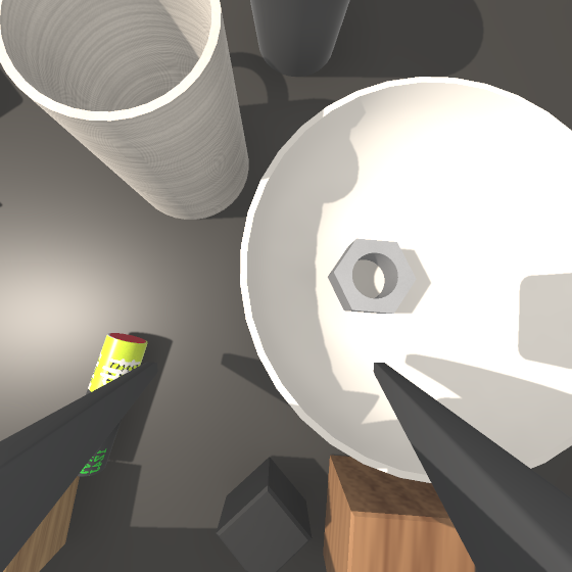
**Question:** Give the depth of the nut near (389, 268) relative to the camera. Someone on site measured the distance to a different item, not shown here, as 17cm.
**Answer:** 16.9cm

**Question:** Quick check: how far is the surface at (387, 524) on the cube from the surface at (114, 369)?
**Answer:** 14.5cm

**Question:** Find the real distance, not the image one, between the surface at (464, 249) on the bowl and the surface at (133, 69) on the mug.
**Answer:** 20.7cm

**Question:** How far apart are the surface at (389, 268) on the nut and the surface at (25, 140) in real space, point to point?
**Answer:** 23.6cm

